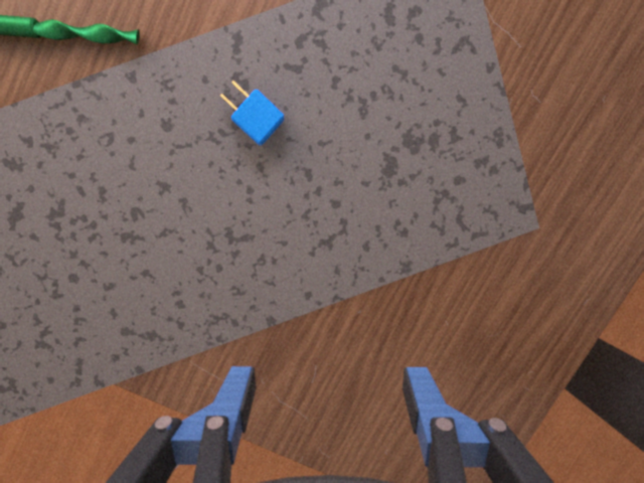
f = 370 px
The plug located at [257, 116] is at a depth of 11 inches.
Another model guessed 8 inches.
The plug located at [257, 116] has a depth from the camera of 11 inches.
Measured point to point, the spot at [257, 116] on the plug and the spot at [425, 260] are 7 inches apart.
